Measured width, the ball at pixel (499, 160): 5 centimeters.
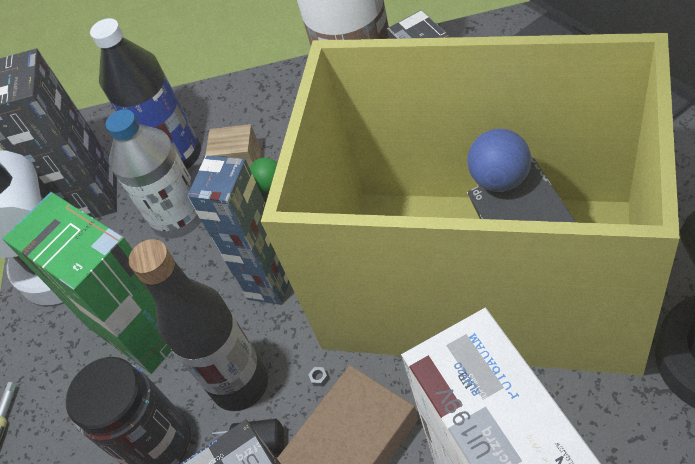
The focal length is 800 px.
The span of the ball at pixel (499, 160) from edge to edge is 5 centimeters.
